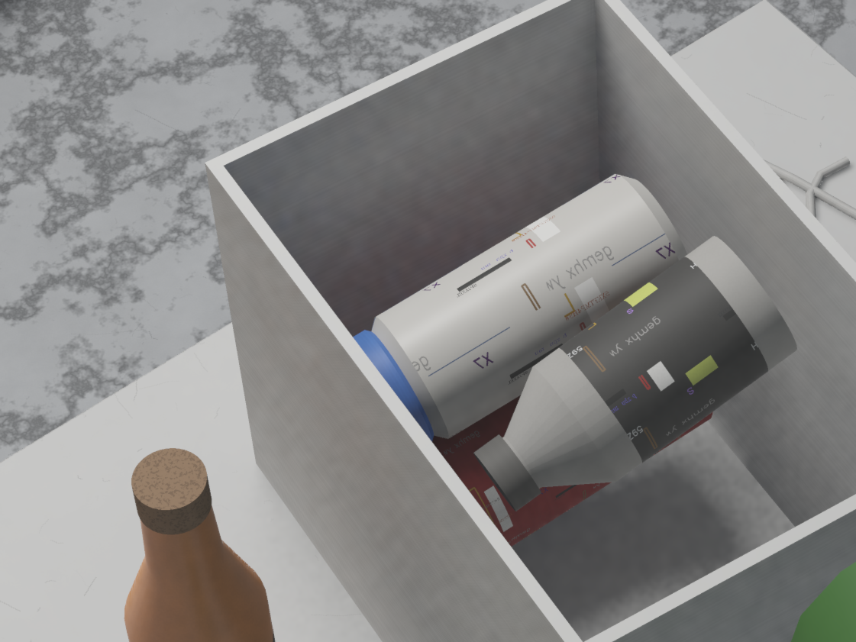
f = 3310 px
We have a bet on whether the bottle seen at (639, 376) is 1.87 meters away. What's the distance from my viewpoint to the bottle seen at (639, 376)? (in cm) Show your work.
Actual span ≈ 13.6 cm
Endpoints: (493, 483), (761, 288)
Span in pixels = √((761 - 493)² + (483 - 288)²) = 331 px
Distance = focal length × actual span / span in pixels = 3310 × 13.6 / 331 = 136.0 cm
